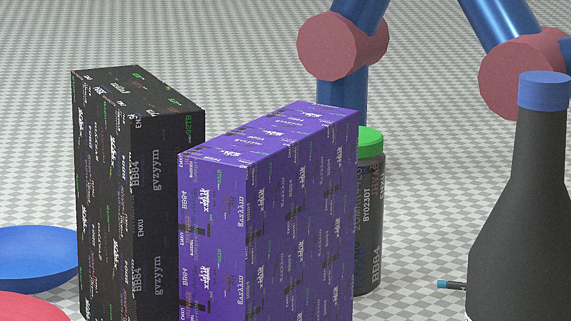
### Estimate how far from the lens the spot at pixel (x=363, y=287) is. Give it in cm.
119.1 centimeters

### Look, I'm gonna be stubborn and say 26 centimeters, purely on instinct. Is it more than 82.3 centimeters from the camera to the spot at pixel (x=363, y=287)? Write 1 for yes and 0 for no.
1

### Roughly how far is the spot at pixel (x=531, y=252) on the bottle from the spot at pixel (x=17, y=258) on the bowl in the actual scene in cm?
63.5 centimeters

